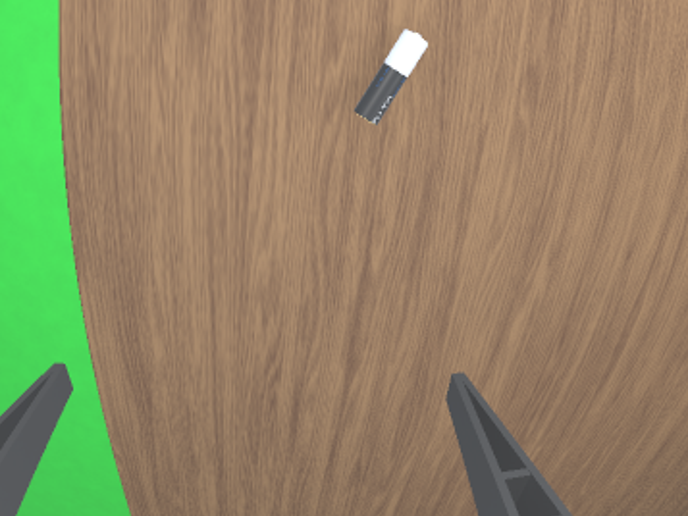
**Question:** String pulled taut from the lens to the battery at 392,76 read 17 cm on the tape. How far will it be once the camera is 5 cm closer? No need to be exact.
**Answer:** 12 cm

